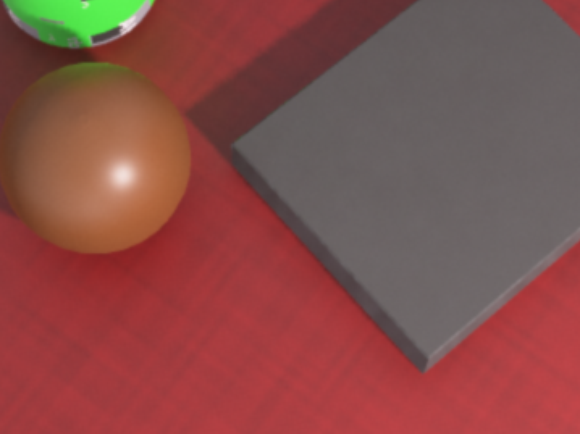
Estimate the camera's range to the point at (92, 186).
~49.5 centimeters
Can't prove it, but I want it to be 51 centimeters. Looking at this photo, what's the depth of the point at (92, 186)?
~49.5 centimeters
